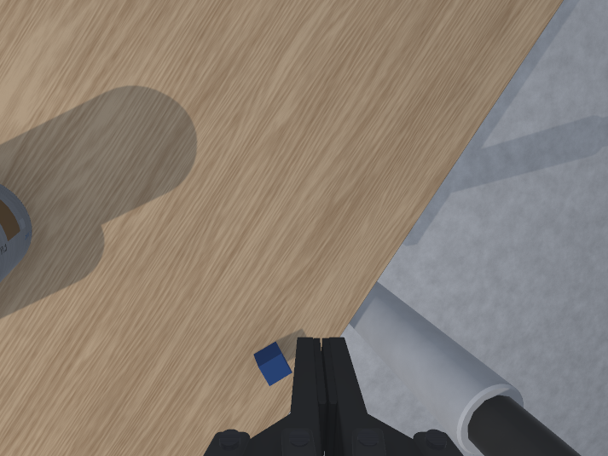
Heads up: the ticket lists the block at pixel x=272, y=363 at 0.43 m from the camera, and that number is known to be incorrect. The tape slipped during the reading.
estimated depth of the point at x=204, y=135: 0.323 m
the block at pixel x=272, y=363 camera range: 0.363 m
